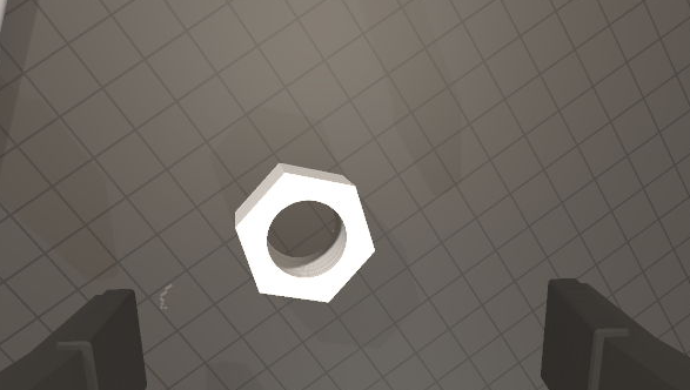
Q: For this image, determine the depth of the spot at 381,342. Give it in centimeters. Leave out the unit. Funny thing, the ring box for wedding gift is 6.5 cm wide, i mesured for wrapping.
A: 16.9
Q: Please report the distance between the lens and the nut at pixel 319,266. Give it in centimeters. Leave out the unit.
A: 14.8
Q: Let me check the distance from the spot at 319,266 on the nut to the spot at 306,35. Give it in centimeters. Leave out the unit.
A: 6.2
